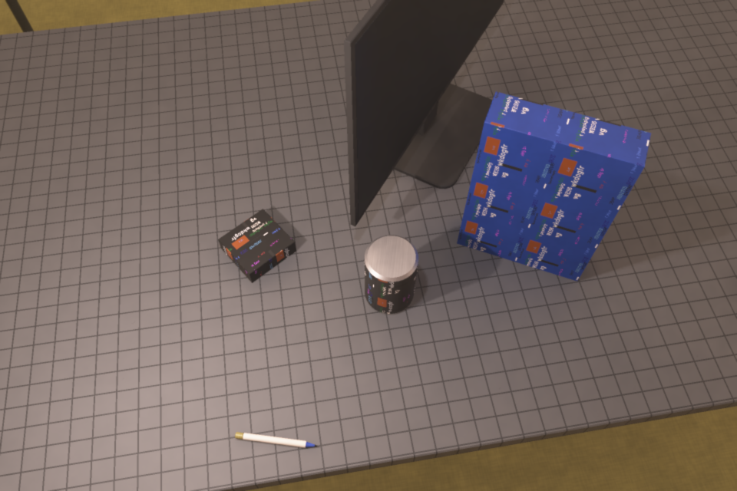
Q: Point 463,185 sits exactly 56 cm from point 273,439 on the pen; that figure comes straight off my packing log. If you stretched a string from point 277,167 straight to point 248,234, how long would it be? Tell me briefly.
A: Straight line: 17.3 cm.
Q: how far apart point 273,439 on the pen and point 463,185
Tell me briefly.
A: 56 cm
